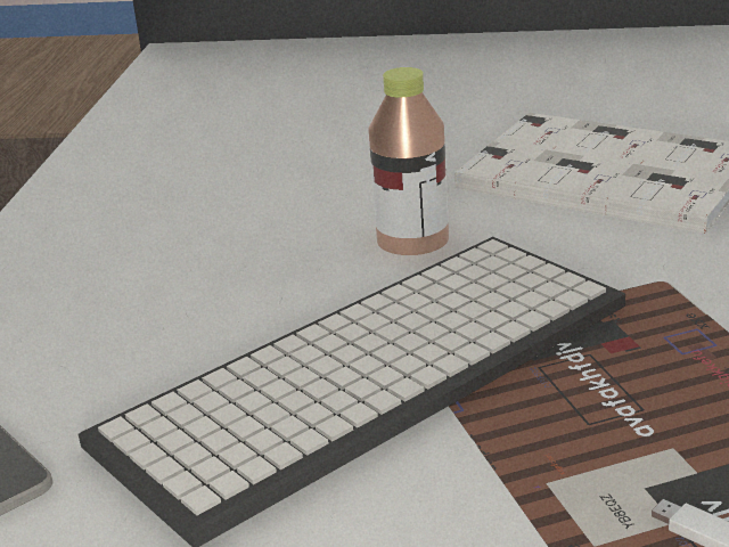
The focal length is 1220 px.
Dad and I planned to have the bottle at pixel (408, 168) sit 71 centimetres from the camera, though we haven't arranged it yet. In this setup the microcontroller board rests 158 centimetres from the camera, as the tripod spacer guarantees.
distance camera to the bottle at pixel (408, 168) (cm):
91
